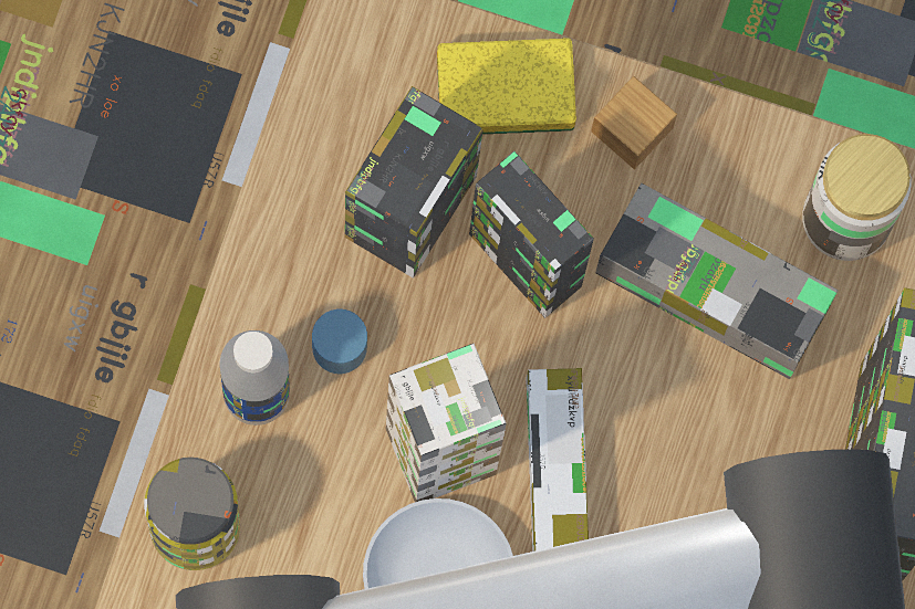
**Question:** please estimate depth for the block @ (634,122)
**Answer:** Somewhere near 3.68m.

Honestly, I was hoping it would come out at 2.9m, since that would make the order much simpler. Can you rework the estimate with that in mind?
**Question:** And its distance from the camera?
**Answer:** About 3.68m from the camera.

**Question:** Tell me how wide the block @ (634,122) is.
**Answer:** Looks like 0.05m.

